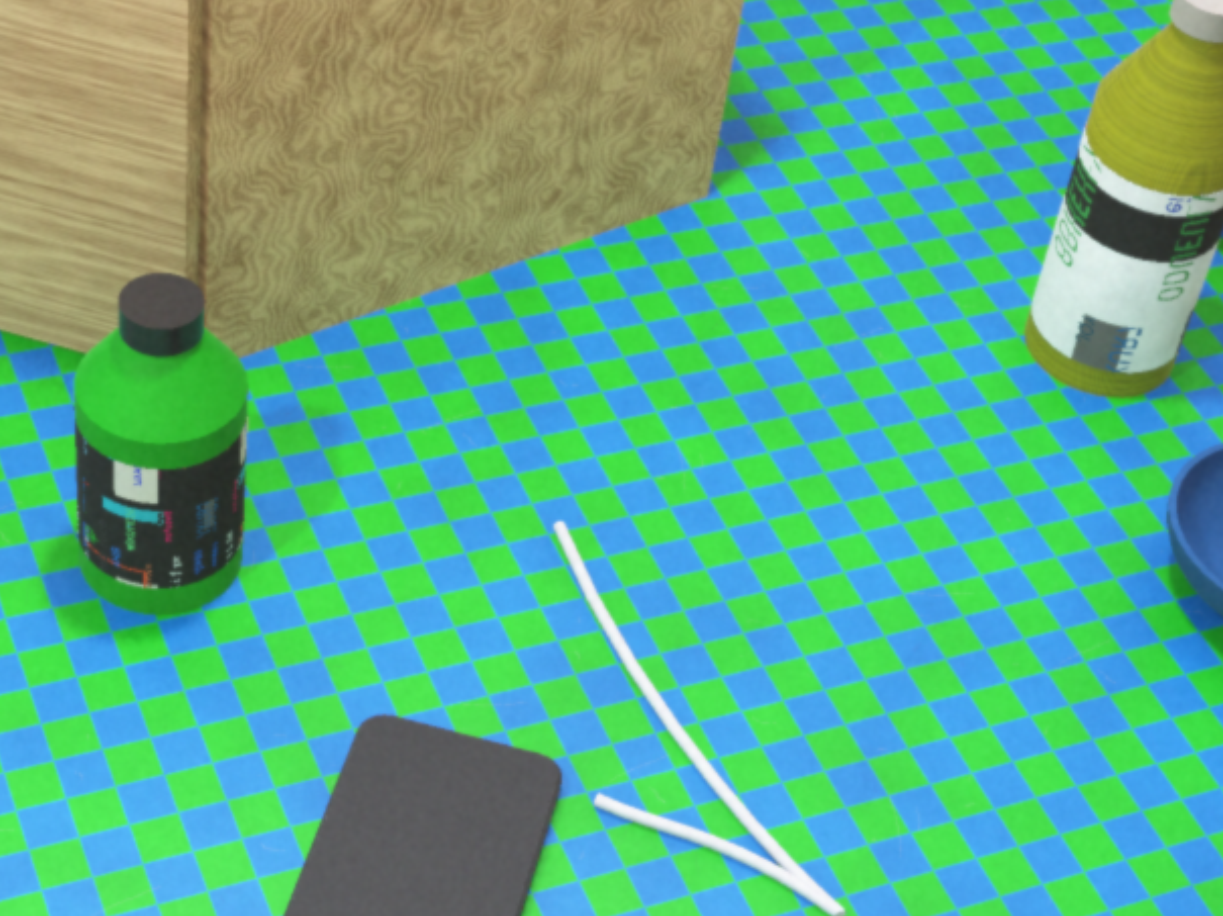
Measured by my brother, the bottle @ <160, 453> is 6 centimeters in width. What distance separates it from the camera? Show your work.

True span = 6.0 cm, as given
Endpoints: (75, 443), (245, 443)
Apparent span = 245 - 75 = 170 px
Focal length ≈ 2620 px
Distance from the camera = focal length · true span / apparent span = 2620 · 6.0 / 170 = 92.5 cm
